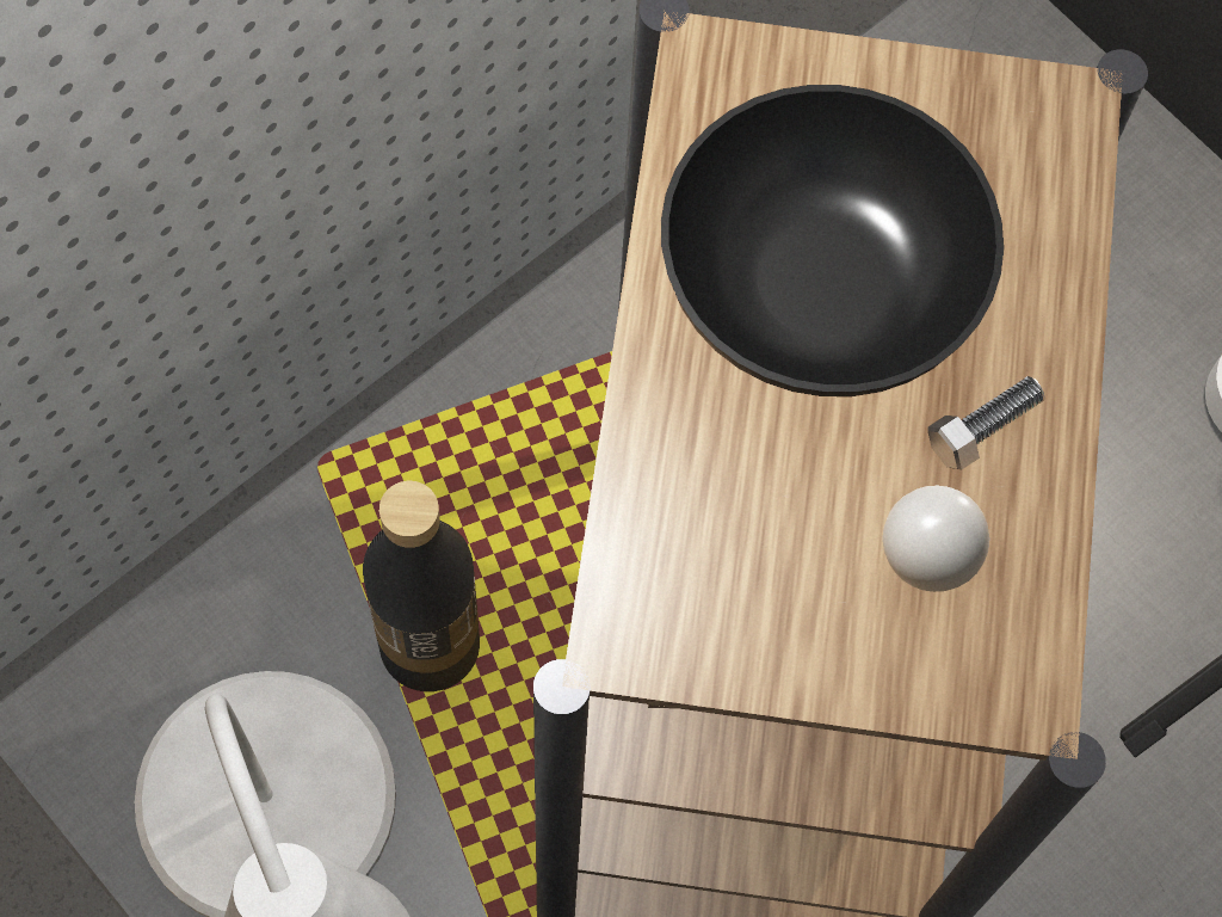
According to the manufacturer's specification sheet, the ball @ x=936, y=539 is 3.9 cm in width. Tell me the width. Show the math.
Actual span ~ 3.9 cm (as stated)
Answer: 3.9 cm
